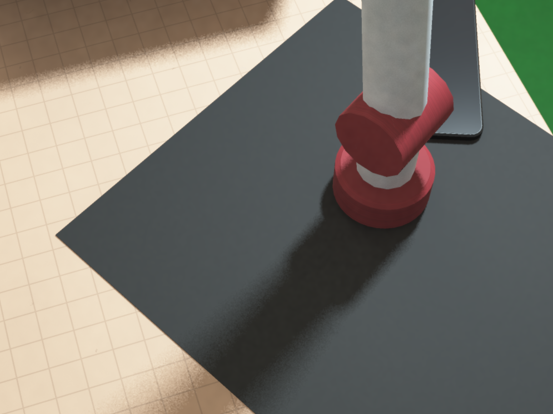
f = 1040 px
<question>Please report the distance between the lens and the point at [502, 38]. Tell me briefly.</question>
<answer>201 centimeters from the camera.</answer>
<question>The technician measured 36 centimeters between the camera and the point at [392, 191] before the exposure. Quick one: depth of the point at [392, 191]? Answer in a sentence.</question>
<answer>That's 36 centimeters.</answer>
